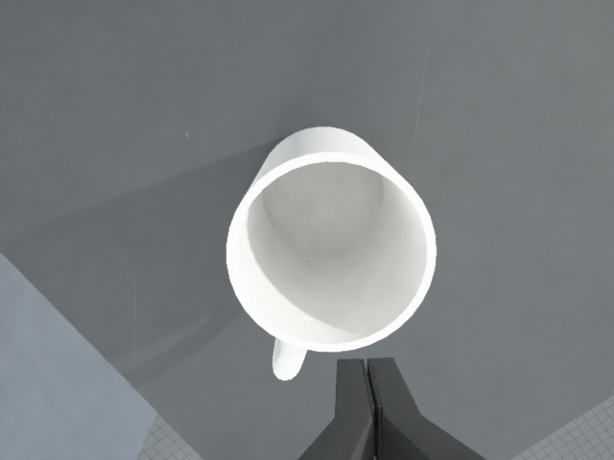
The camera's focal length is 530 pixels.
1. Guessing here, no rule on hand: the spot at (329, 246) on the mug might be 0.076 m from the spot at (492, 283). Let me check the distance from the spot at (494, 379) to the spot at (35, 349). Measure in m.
0.708
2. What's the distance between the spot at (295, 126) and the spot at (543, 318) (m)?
0.183
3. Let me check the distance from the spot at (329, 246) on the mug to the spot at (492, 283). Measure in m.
0.098
